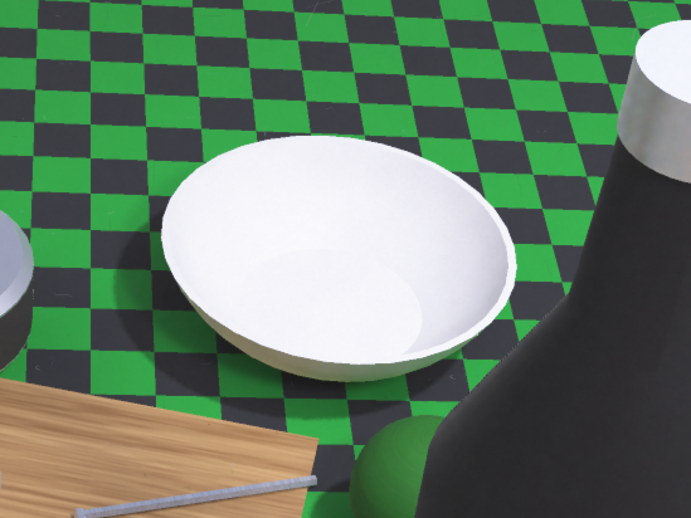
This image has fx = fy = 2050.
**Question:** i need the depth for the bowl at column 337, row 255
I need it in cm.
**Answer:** ~79.7 cm

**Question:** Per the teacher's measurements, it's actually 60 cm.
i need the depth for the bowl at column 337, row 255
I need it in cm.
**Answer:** 60 cm

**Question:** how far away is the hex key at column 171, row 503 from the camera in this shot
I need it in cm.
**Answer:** ~51.7 cm

